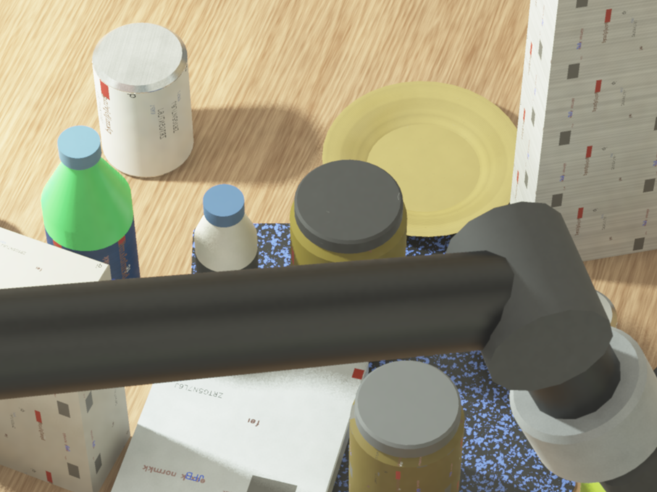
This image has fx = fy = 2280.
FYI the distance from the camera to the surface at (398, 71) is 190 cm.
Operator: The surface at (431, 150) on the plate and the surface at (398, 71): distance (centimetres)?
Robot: 9.4 cm
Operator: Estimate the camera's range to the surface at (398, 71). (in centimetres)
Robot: 190 cm
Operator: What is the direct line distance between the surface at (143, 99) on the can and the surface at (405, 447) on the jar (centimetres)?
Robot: 38.5 cm
